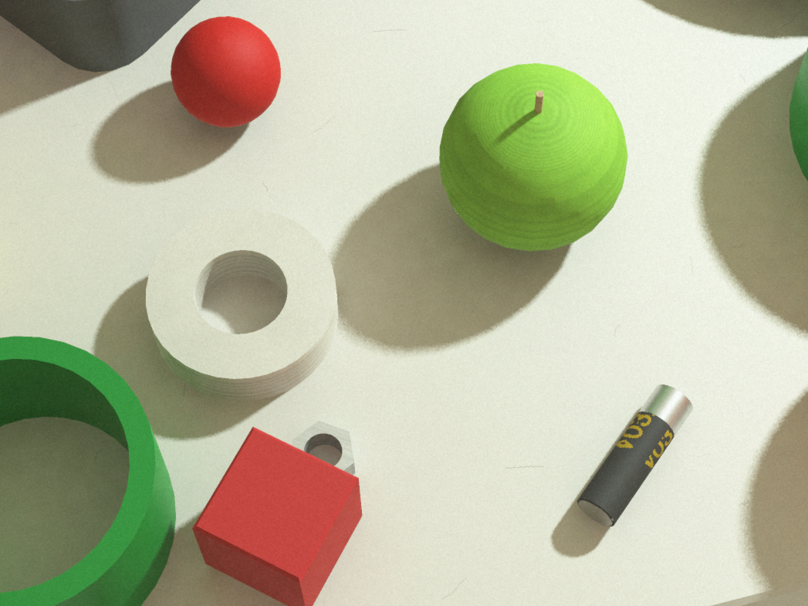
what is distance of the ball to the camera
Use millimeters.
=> approx. 595 millimeters
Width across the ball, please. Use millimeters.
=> approx. 39 millimeters
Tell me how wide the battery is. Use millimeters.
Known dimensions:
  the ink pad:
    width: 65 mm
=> approx. 14 millimeters
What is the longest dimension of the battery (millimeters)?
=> approx. 52 millimeters
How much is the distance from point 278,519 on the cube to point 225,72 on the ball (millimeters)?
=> approx. 167 millimeters
